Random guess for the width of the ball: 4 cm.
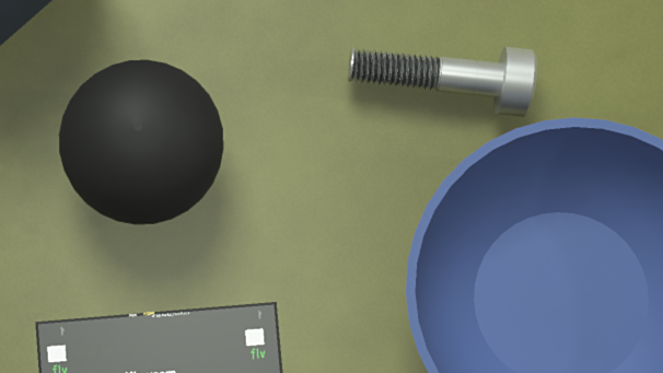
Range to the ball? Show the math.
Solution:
Actual size ≈ 5.2 cm
Edge pixels: (59, 142), (222, 142)
Size in the image = 222 - 59 = 163 px
Focal length ≈ 1700 px
Distance = focal length · actual size / size in the image = 1700 · 5.2 / 163 = 54.2 cm
